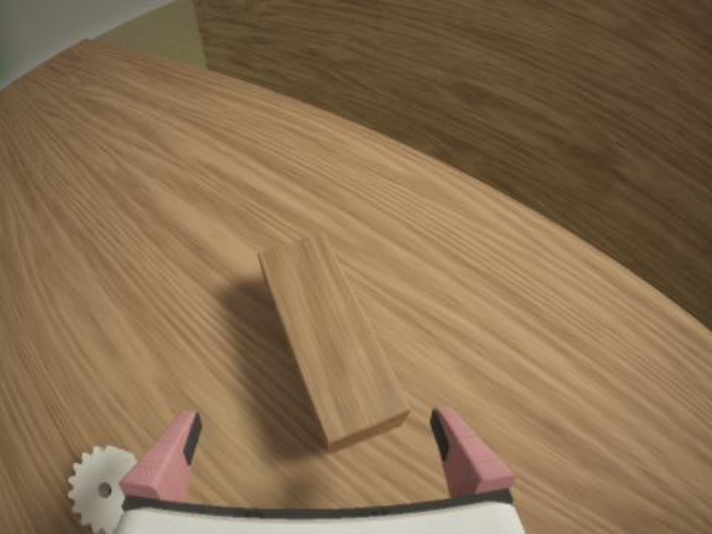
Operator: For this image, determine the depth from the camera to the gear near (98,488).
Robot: ~15.6 centimeters
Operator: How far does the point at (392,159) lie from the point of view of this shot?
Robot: ~33.4 centimeters
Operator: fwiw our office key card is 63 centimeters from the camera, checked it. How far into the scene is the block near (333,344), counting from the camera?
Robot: ~19.1 centimeters
